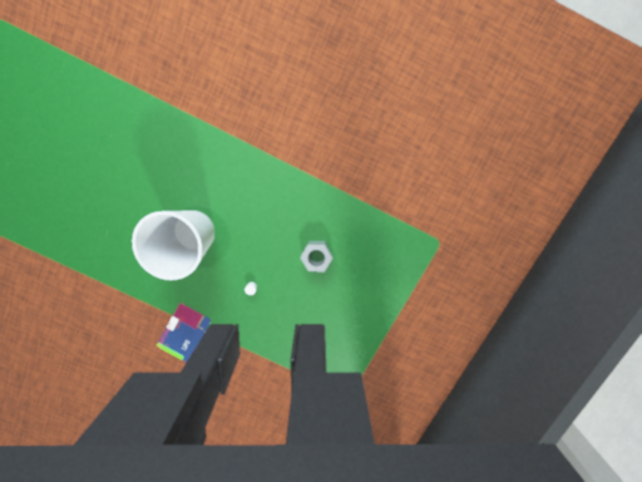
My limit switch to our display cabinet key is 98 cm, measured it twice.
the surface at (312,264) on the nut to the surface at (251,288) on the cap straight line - 9.7 cm
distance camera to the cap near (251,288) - 52.3 cm
